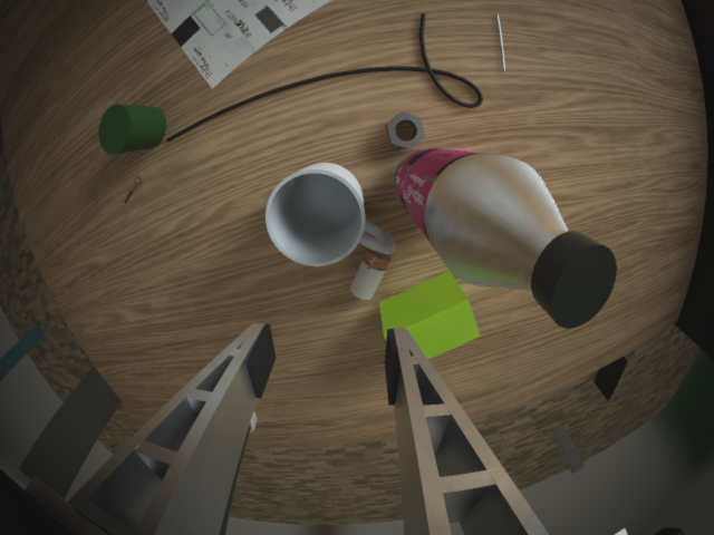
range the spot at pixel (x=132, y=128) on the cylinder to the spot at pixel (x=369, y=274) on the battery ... 280 millimetres
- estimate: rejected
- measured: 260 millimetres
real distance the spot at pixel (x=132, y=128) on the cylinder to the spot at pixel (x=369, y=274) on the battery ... 260 millimetres
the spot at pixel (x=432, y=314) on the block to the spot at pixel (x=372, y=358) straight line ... 128 millimetres
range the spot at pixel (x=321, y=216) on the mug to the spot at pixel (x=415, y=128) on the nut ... 117 millimetres
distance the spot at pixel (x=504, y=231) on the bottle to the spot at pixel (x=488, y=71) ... 219 millimetres
